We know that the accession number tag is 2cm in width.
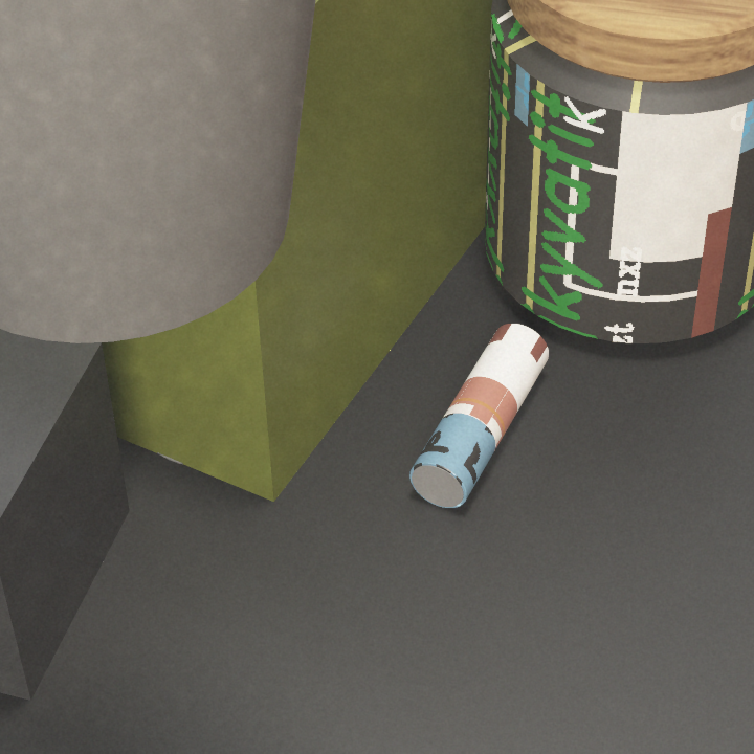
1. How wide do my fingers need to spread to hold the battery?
1.4cm
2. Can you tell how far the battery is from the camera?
45.6cm
